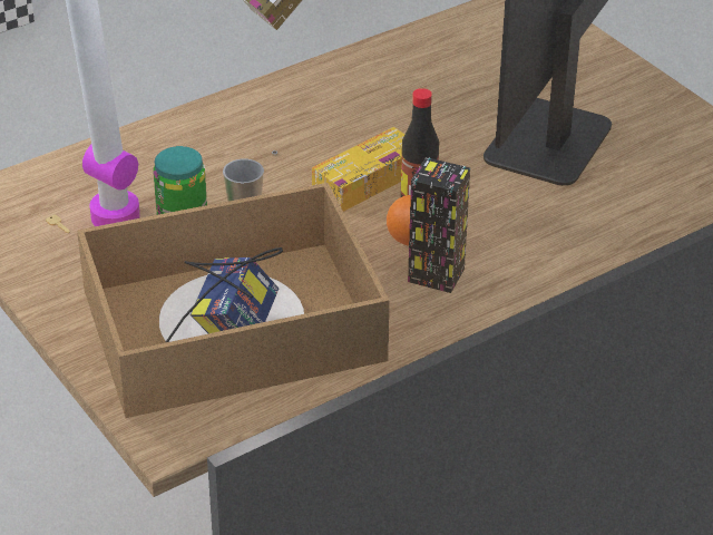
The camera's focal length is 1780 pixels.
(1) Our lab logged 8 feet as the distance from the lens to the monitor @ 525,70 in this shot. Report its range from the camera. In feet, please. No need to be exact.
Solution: 8 feet
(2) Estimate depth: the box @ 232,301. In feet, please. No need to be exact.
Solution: approx. 7 feet
